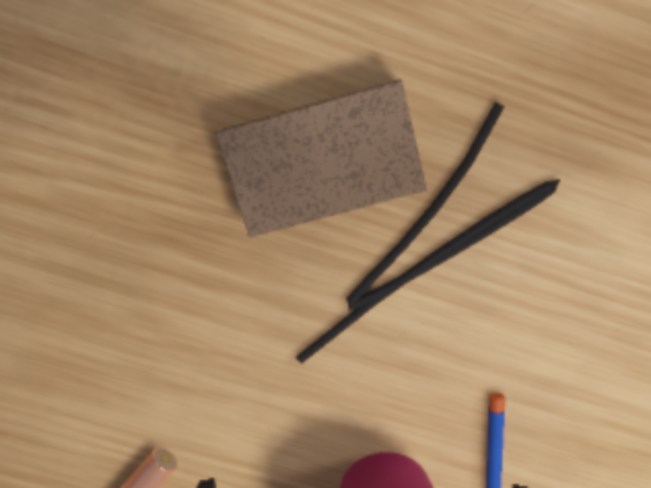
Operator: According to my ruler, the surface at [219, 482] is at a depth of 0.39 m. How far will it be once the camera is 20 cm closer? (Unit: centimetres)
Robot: 19 cm
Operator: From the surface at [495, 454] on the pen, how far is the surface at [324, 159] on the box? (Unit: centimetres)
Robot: approximately 20.9 cm
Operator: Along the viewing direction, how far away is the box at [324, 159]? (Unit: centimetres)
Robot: approximately 30.9 cm
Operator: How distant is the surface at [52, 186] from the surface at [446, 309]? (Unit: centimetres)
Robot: approximately 23.1 cm
